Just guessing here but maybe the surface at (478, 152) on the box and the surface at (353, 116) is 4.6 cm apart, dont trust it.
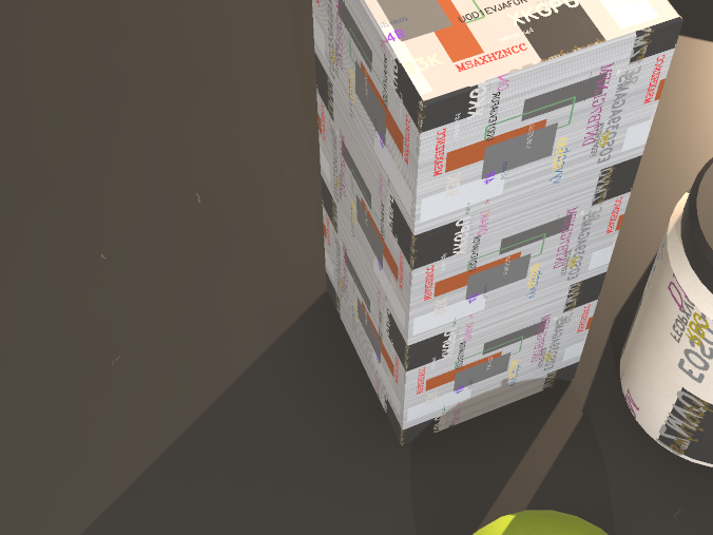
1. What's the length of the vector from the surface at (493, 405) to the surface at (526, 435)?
Approximately 1.6 cm.
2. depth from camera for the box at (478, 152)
Approximately 31.4 cm.
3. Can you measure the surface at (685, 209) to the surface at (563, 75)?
Approximately 9.8 cm.
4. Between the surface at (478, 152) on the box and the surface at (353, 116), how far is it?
Approximately 5.2 cm.
